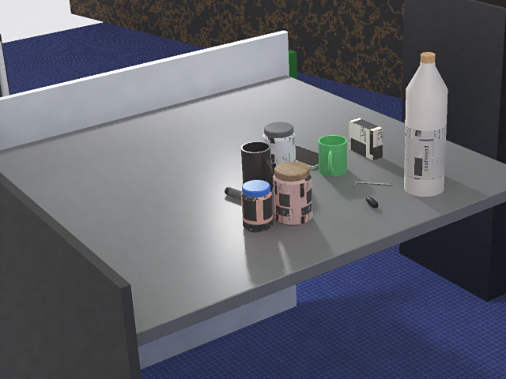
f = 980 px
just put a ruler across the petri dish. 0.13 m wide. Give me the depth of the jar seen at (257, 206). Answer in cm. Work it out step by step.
Actual size ≈ 10.8 cm
Opposite edges: (255, 180), (258, 232)
Size in pixels = sqrt((258 - 255)^2 + (232 - 180)^2) = 52 px
Distance = focal length * actual size / size in pixels = 980 * 10.8 / 52 = 203.5 cm
